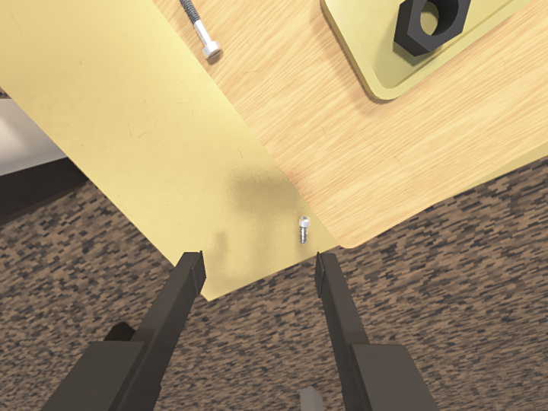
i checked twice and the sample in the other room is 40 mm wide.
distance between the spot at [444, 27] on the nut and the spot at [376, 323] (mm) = 1922
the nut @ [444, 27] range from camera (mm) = 161
